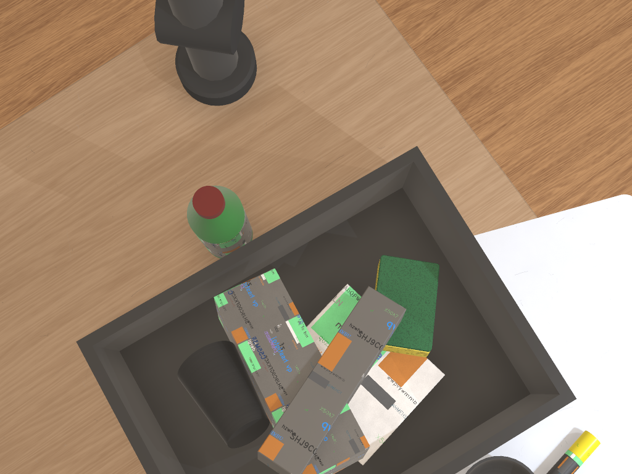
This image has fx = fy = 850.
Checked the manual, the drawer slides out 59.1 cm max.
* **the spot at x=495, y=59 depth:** 180 cm
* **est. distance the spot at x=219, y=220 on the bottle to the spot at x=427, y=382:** 28.1 cm
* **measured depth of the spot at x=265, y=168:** 100.2 cm
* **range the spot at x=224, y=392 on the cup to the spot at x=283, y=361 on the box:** 6.4 cm
